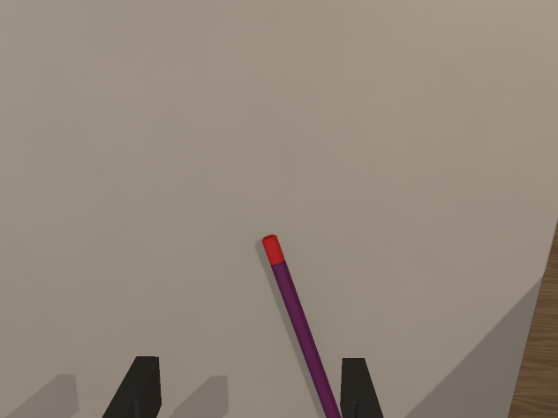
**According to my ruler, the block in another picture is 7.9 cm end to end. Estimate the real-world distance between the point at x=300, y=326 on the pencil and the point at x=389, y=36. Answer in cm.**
15

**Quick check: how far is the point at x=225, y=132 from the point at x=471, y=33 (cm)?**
12.4

